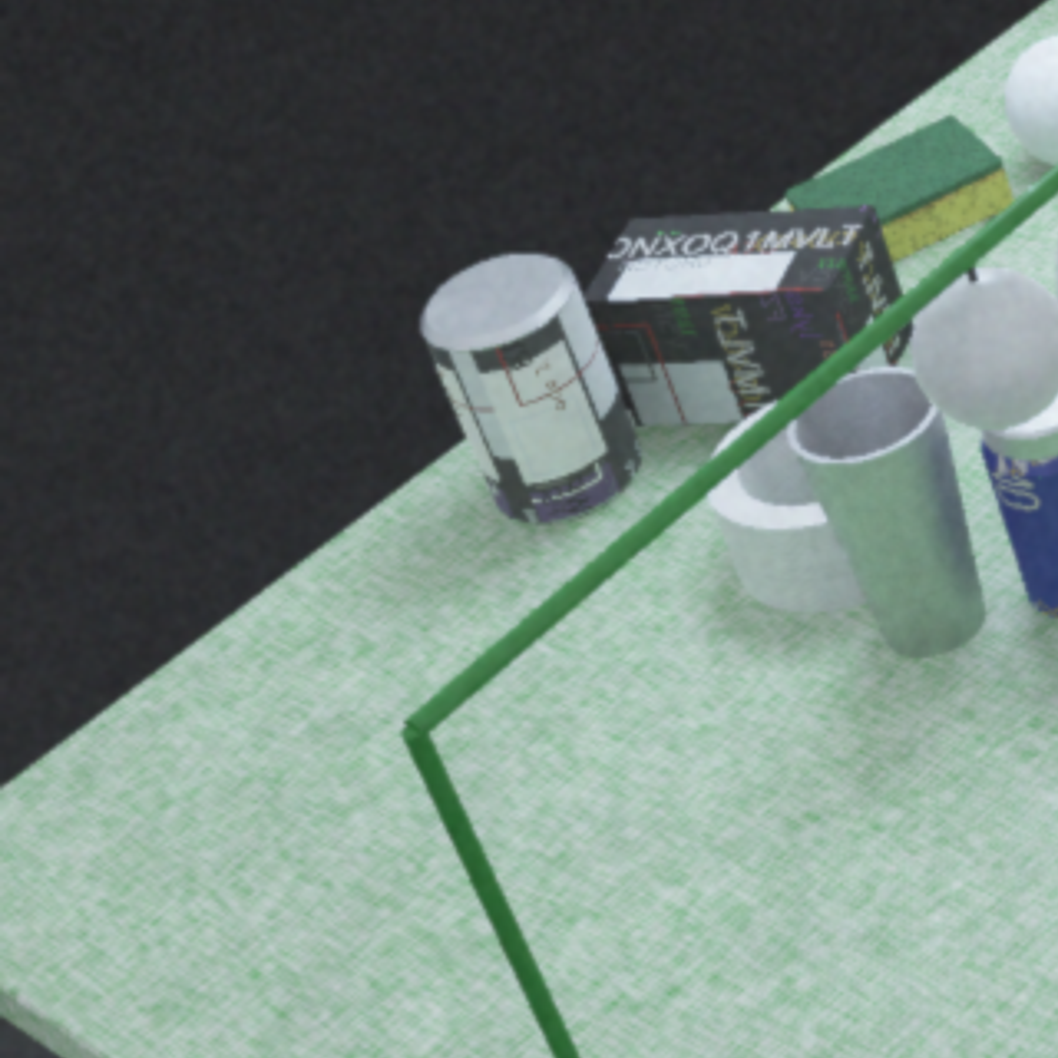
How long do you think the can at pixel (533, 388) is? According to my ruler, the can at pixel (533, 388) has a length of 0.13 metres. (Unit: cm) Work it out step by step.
True size ≈ 13.0 cm (given)
There's nothing to calculate: the length is 13.0 cm.
